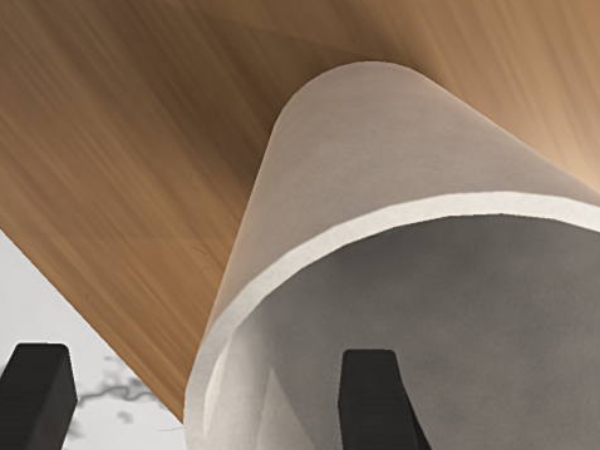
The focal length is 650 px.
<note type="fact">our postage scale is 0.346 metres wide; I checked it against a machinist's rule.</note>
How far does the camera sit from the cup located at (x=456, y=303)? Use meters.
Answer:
0.168
